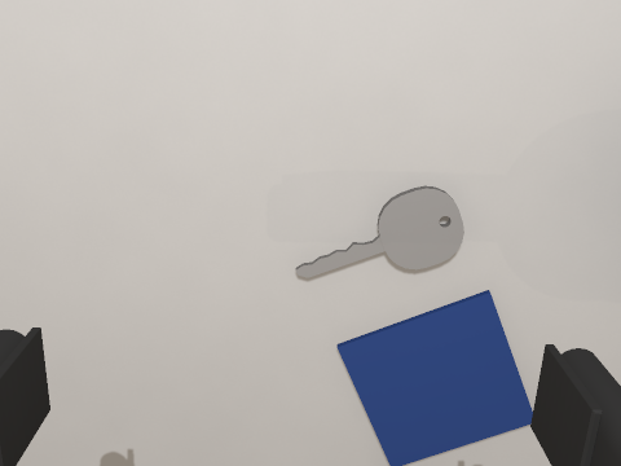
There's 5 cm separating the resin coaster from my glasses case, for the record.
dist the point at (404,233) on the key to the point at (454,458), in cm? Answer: approx. 9.8 cm
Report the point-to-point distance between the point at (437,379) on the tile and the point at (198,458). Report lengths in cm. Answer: approx. 10 cm
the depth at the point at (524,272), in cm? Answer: approx. 23 cm
